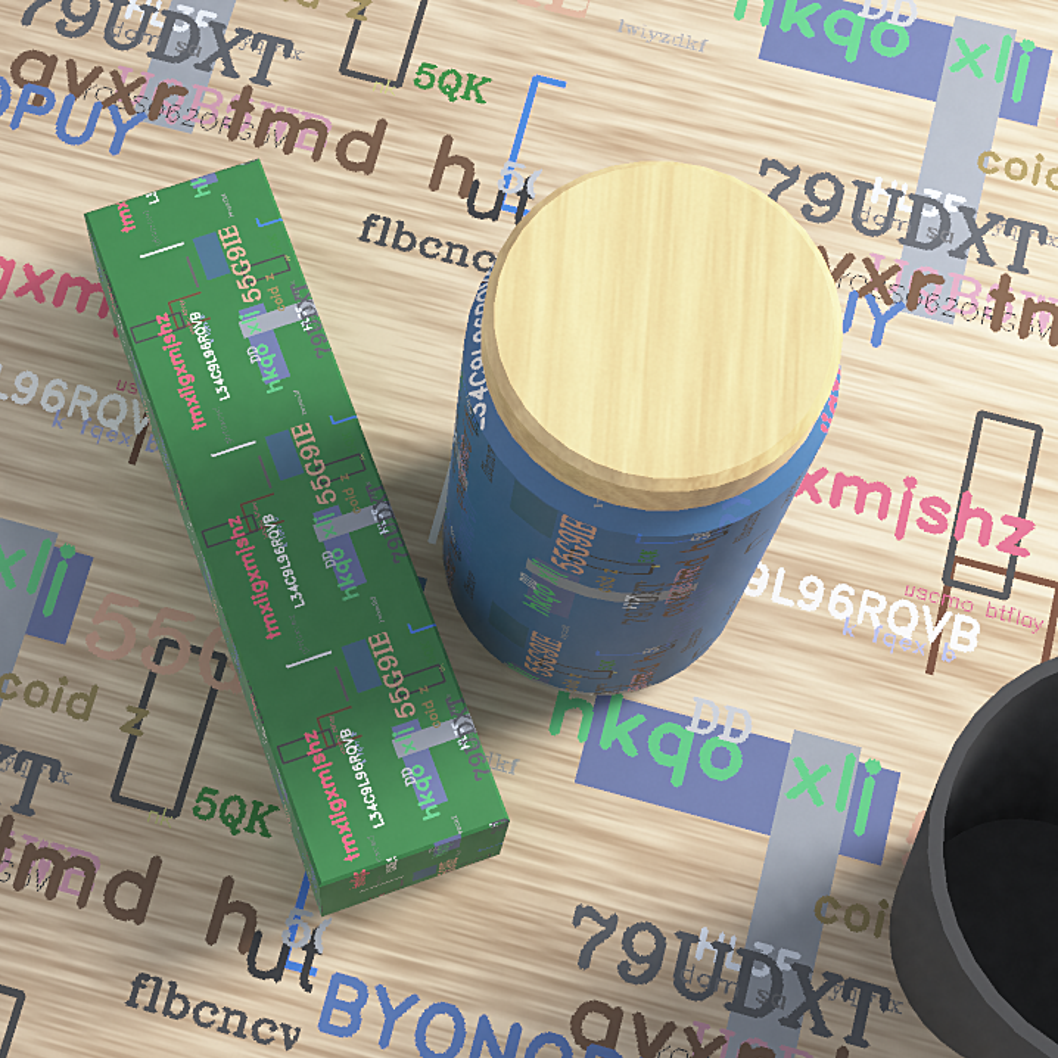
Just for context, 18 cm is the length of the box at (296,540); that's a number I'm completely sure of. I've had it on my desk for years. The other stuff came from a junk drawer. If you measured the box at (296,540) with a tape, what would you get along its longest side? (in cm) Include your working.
Actual span ≈ 18.0 cm (given)
So the length is 18.0 cm.
